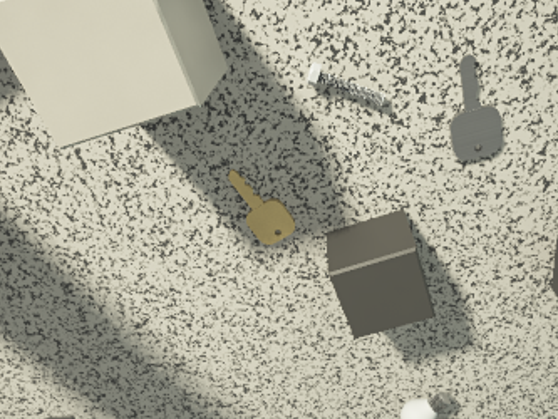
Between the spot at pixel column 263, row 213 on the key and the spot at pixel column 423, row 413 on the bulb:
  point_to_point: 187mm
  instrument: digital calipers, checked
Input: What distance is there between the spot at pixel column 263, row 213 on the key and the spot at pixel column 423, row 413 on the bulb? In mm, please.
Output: 187mm.
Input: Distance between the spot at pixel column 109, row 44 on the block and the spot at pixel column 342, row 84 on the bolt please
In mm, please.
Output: 114mm.
